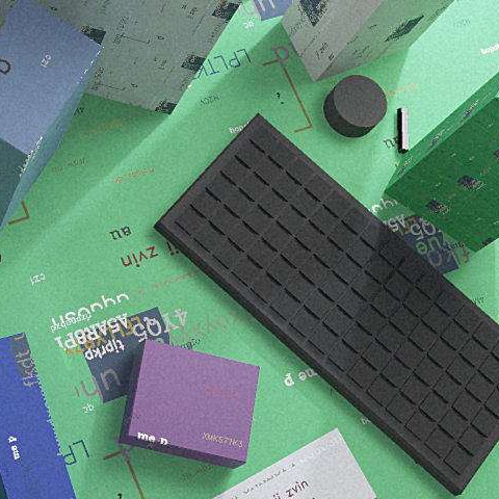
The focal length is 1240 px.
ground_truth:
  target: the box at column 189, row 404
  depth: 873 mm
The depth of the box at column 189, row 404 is 873 mm.
